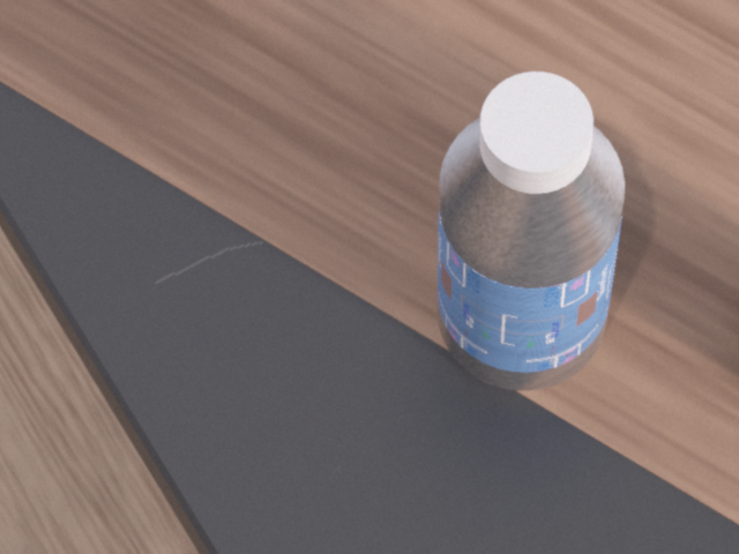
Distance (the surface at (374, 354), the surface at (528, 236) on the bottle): 0.109 m
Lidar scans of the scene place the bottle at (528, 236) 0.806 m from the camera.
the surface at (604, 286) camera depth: 0.853 m
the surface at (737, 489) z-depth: 0.88 m
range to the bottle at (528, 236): 0.806 m
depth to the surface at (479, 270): 0.825 m
